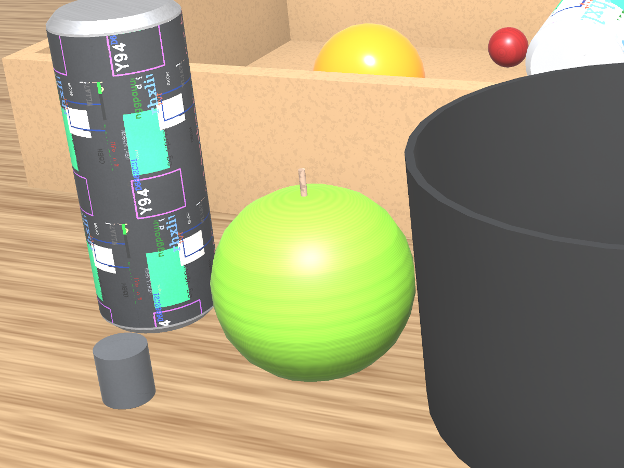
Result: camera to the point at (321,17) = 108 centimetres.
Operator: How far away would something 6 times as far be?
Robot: 648 centimetres.
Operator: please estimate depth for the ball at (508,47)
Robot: 94.7 centimetres.
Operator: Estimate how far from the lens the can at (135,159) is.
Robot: 57.3 centimetres.
